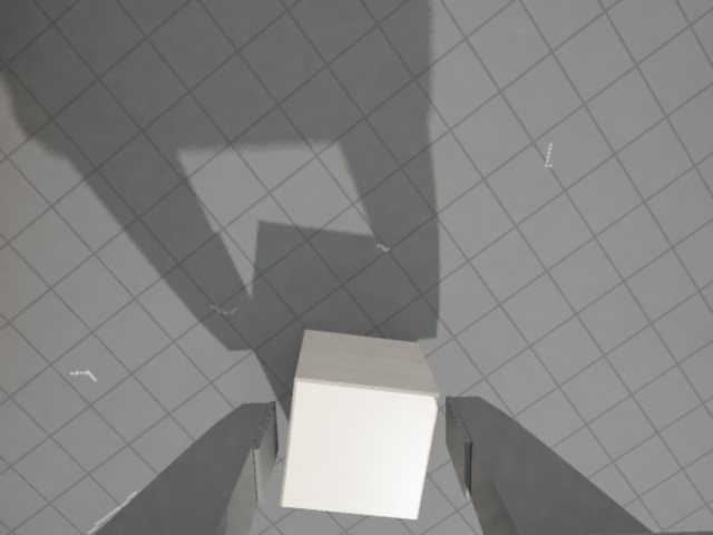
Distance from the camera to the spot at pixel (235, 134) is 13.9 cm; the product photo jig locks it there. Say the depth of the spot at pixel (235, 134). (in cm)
13.9
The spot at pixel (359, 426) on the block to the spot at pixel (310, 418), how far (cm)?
1.2
